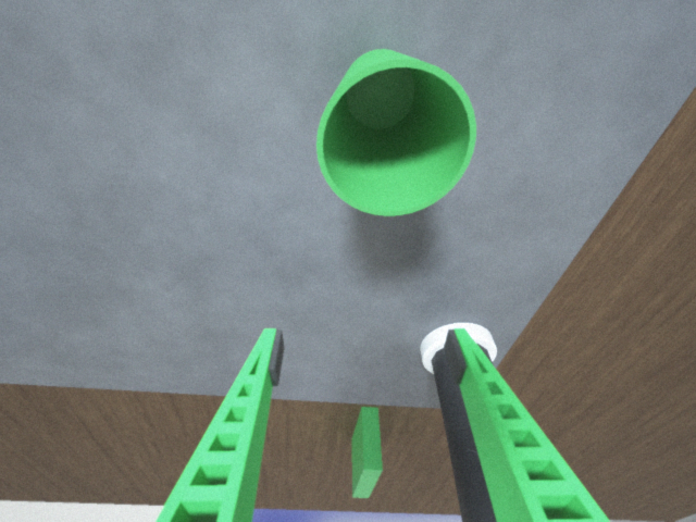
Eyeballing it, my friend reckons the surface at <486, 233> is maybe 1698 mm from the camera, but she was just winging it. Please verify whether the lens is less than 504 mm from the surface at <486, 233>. yes
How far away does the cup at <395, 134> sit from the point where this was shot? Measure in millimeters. roughly 248 mm
